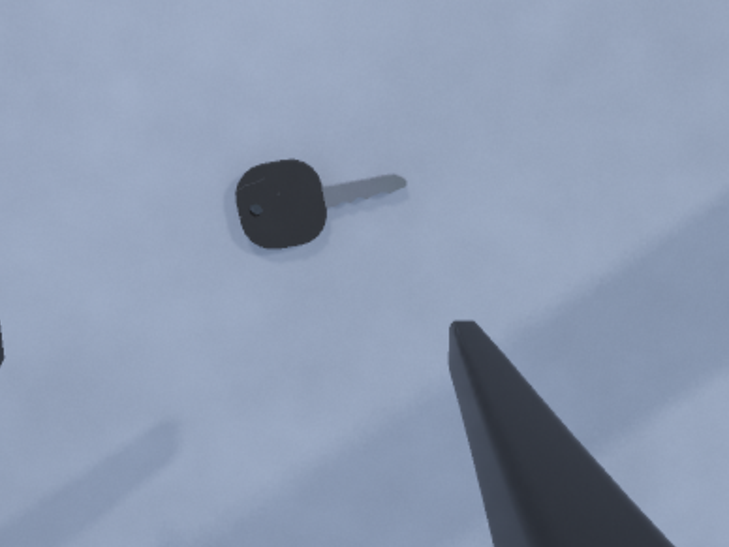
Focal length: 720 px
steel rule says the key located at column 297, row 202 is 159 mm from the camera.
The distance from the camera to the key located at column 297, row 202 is 159 mm.
